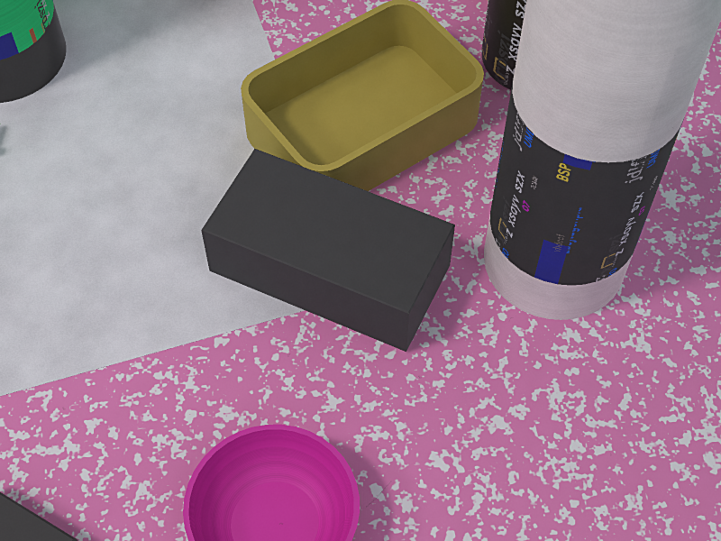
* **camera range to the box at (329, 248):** 662mm.
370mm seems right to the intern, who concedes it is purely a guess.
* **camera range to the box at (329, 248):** 662mm.
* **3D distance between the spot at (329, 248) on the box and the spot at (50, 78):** 262mm.
